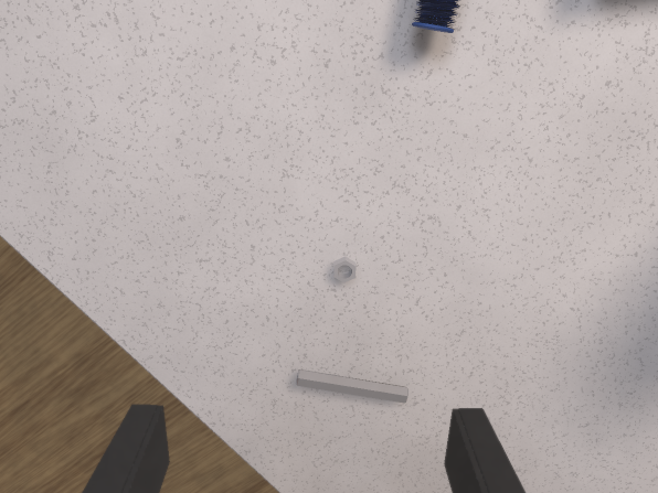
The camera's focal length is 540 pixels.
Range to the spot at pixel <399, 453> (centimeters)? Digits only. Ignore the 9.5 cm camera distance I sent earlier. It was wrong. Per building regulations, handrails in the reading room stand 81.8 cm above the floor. 28.3
